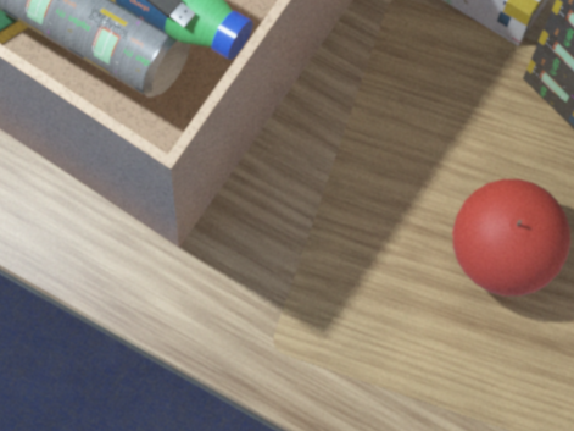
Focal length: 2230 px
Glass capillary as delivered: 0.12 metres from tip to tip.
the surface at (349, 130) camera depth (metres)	1.6
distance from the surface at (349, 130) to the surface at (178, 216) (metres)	0.17
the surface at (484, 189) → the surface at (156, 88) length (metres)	0.24
